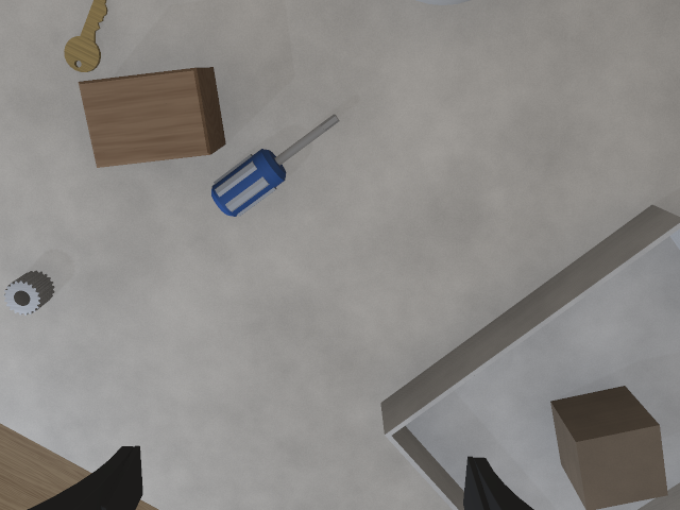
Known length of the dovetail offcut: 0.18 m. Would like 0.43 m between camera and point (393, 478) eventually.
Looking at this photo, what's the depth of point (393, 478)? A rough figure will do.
around 0.45 m
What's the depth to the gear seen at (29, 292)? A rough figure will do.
around 0.39 m
